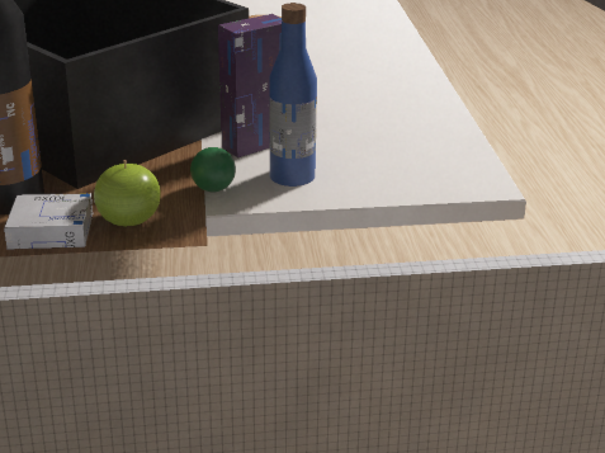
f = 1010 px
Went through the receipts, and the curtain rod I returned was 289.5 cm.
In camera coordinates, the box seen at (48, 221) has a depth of 115.1 cm.
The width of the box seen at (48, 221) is 9.2 cm.
